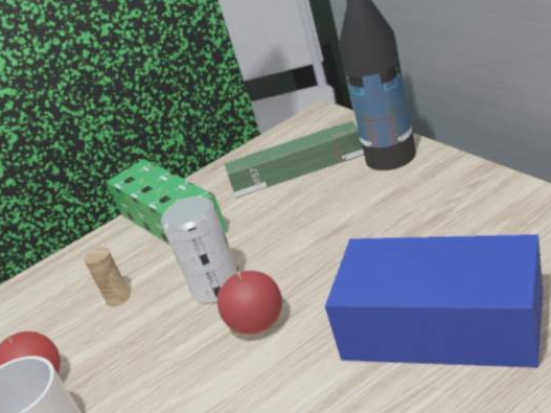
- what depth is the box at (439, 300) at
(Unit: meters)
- 0.739 meters
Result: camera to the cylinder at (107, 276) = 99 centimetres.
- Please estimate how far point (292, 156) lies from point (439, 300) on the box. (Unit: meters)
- 0.455 meters
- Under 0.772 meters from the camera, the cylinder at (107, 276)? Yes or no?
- no
